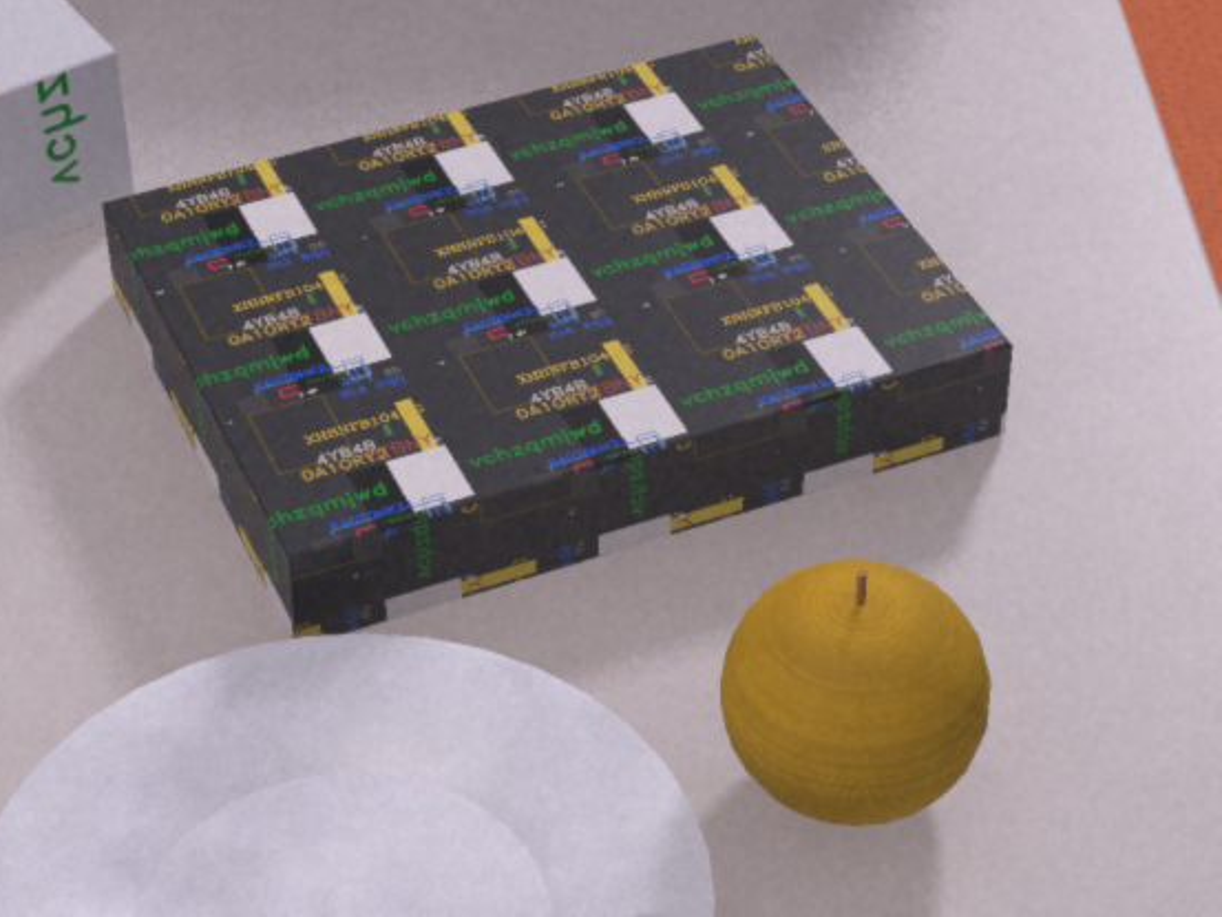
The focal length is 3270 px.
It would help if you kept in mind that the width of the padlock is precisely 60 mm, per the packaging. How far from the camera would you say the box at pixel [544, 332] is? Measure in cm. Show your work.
True span ≈ 22.5 cm
Edges: (186, 429), (901, 213)
Span in pixels = √((901 - 186)² + (429 - 213)²) = 747 px
Distance = focal length · true span / span in pixels = 3270 · 22.5 / 747 = 98.5 cm
